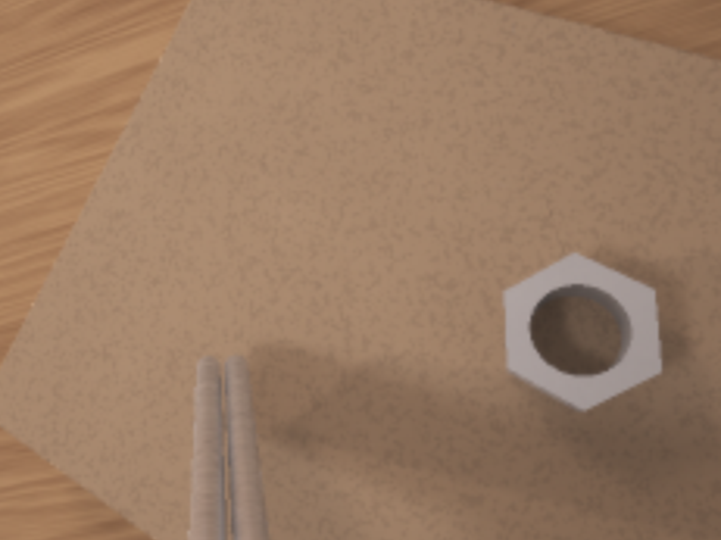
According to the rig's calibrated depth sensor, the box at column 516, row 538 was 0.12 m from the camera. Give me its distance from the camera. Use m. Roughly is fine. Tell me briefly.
Based on your figure, 0.12 m.
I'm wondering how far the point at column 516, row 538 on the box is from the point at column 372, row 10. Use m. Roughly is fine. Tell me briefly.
Straight line: 0.1 m.
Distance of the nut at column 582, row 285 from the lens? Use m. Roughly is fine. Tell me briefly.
0.12 m from the camera.
